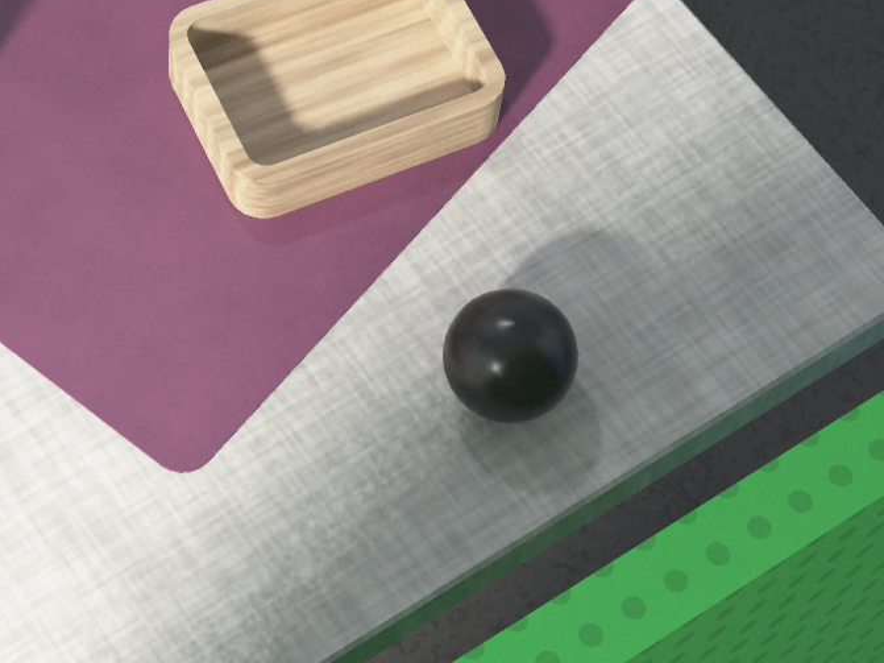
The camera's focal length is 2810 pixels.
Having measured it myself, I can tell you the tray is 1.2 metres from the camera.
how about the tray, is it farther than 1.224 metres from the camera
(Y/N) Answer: N
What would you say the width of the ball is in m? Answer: ~0.052 metres
